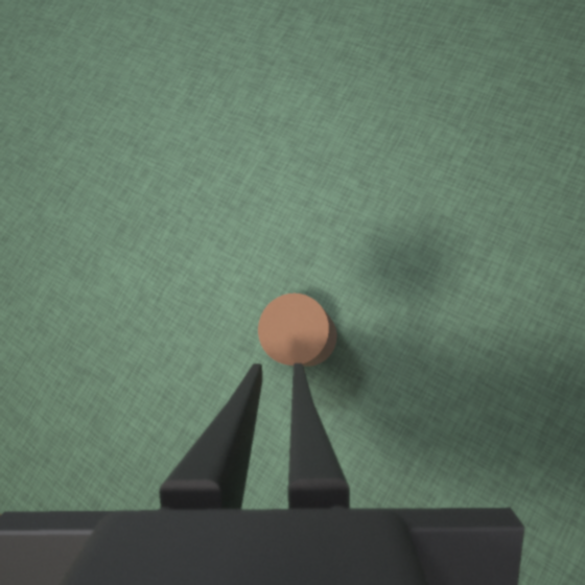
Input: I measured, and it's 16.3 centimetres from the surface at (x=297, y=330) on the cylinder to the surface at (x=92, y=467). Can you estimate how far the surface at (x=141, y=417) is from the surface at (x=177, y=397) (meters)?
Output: 0.026 meters
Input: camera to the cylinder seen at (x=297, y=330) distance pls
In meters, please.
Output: 0.181 meters
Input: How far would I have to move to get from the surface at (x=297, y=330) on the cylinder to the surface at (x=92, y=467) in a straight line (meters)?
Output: 0.163 meters
